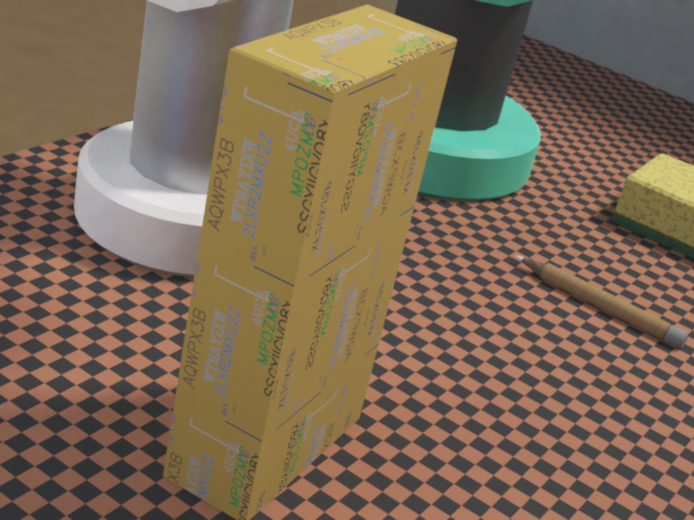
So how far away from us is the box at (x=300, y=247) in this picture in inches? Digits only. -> 13.8
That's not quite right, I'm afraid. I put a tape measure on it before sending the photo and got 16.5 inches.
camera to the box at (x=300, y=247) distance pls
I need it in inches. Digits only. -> 16.5
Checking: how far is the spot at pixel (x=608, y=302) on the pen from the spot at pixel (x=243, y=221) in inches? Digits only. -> 13.8
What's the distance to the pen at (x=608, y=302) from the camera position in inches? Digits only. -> 28
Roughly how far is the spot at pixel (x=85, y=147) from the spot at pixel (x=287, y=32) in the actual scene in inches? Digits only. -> 11.2
